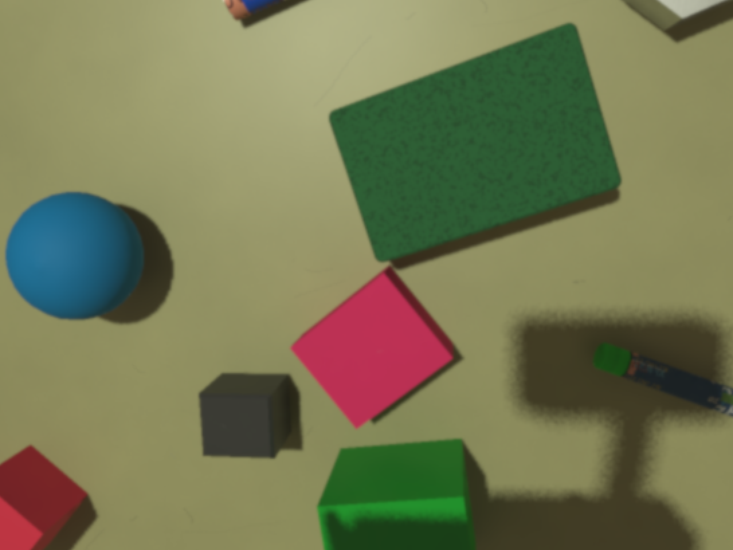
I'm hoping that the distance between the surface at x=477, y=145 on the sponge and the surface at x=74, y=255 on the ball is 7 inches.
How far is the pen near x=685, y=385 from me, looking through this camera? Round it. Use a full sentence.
Seen from the camera, the pen near x=685, y=385 lies at a depth of 10 inches.
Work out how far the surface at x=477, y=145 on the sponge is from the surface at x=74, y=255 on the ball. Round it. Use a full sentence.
The direct distance between the surface at x=477, y=145 on the sponge and the surface at x=74, y=255 on the ball works out to 6 inches.
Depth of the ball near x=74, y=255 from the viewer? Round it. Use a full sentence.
Along the camera's viewing axis, the ball near x=74, y=255 is 9 inches out.
